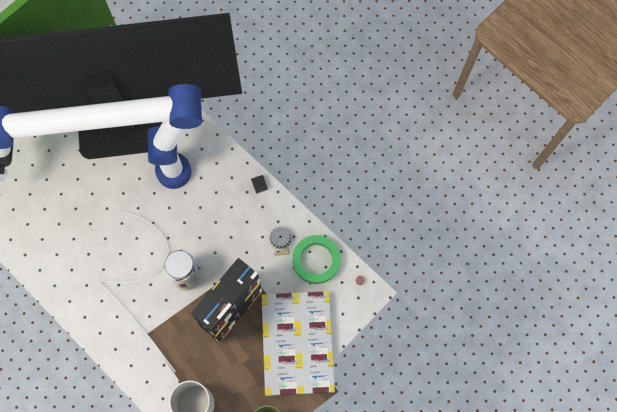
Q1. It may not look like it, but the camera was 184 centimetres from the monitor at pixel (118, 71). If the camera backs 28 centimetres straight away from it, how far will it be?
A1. 212 centimetres

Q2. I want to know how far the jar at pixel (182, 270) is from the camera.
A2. 188 centimetres

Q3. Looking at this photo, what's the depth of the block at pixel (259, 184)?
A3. 206 centimetres

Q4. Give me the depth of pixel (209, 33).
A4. 173 centimetres

